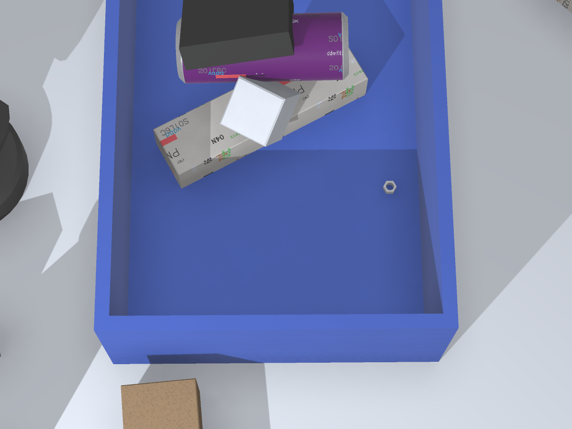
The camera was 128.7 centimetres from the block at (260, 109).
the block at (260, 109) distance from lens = 128.7 centimetres
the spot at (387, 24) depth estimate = 143.4 centimetres
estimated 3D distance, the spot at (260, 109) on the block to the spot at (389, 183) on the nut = 17.4 centimetres
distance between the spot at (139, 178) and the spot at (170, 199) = 3.9 centimetres
